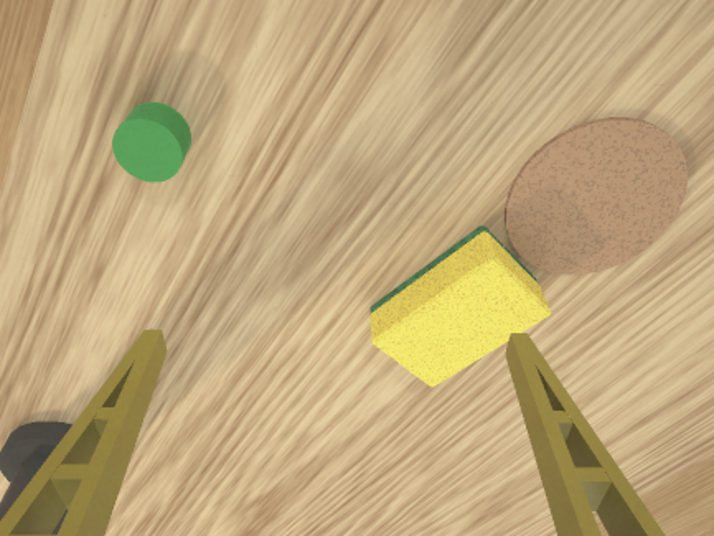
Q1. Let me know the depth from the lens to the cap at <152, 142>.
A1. 0.28 metres

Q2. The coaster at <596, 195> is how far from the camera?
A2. 0.33 metres

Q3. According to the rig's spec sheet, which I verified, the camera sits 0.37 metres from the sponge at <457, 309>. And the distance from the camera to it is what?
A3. 0.37 metres

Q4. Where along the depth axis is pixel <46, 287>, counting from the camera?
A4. 0.4 metres

